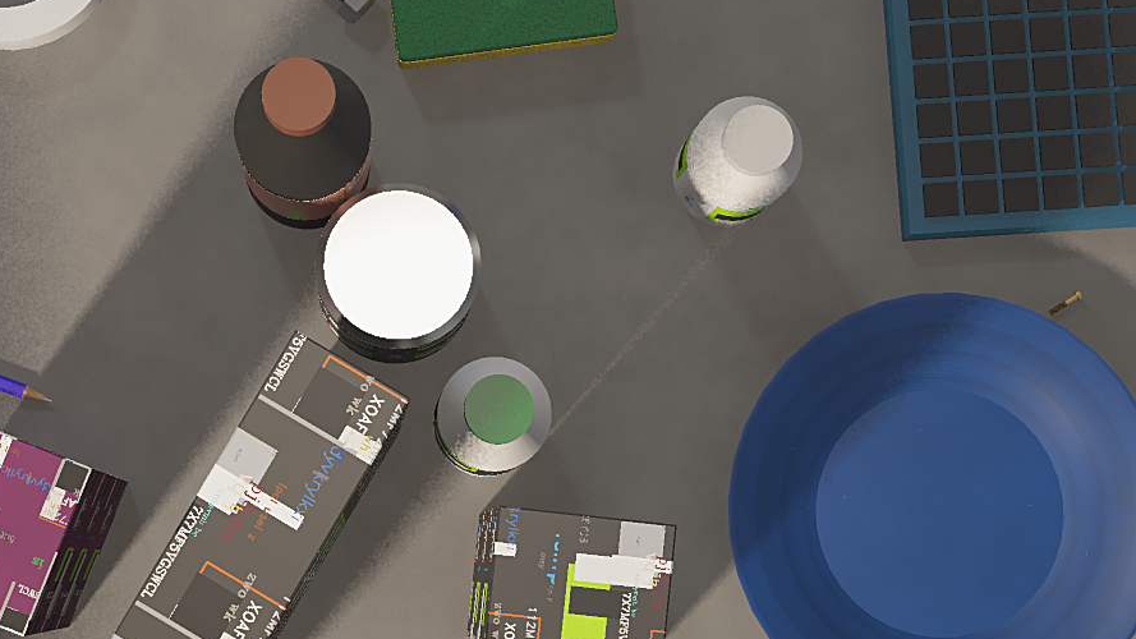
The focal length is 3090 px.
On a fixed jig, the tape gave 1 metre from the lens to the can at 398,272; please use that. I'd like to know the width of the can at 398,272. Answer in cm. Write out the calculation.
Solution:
Distance = 100.0 cm (from the question)
Endpoints: (317, 284), (481, 261)
Apparent span = √((481 - 317)² + (284 - 261)²) = 166 px
Real span = distance × apparent span / focal length = 100.0 × 166 / 3090 = 5.4 cm
